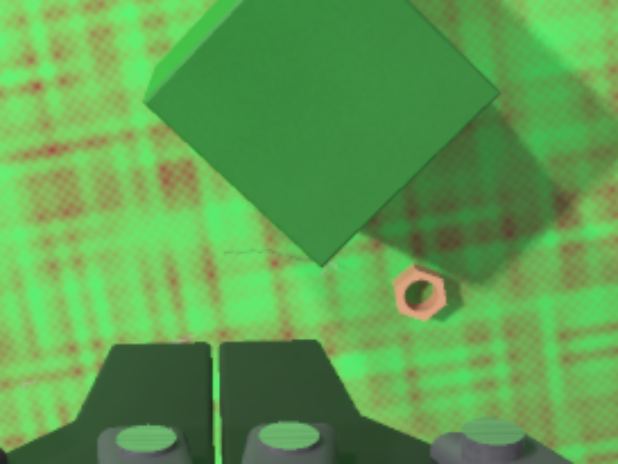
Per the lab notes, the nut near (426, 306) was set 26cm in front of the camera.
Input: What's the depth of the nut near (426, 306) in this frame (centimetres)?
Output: No need to estimate: it's 26cm.
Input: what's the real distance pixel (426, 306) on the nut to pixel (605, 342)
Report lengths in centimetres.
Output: Straight line: 3.9cm.
